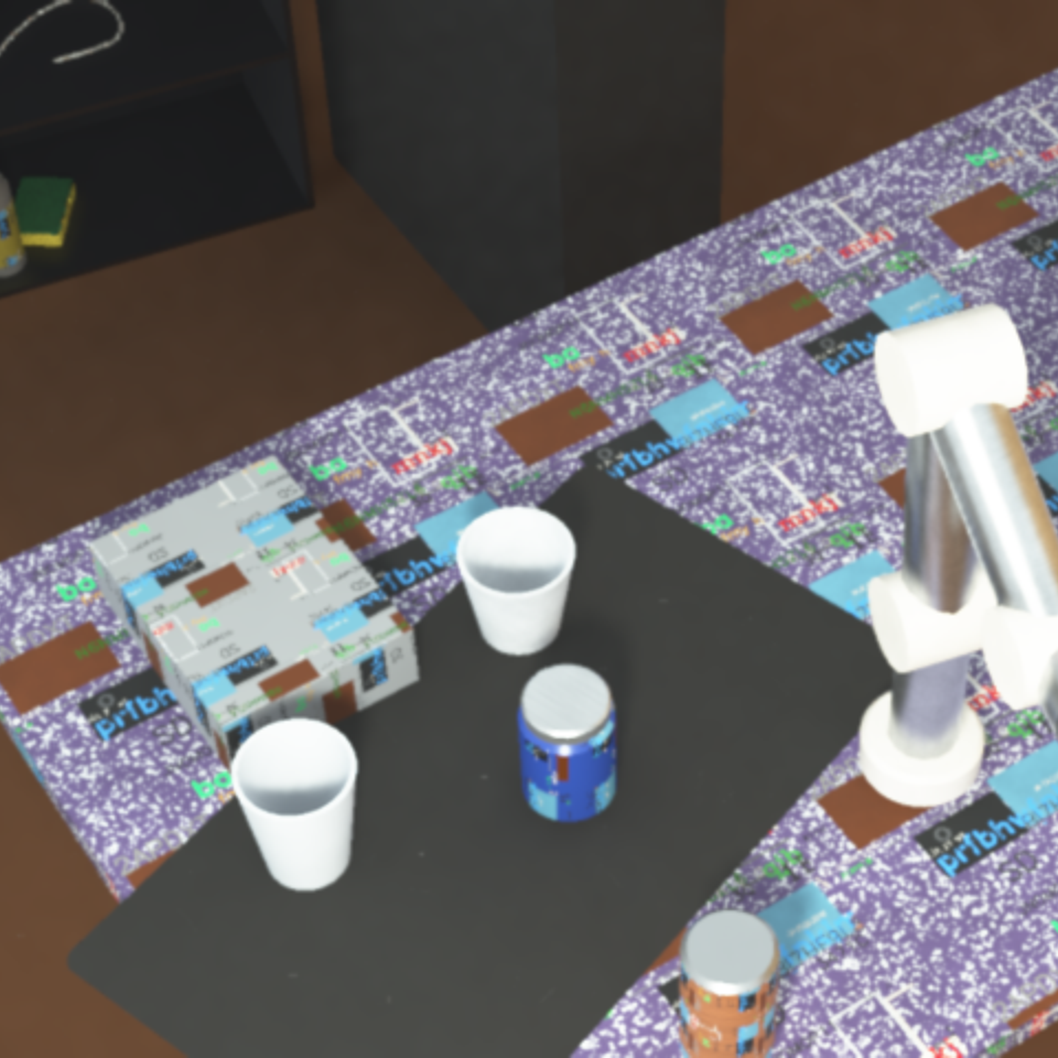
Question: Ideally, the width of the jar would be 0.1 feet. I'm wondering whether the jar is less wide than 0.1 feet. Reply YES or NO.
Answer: NO

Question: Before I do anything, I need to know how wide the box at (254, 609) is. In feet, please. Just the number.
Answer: 0.6

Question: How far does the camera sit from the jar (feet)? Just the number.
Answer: 6.5

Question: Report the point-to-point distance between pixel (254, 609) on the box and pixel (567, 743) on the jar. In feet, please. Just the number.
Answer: 0.9

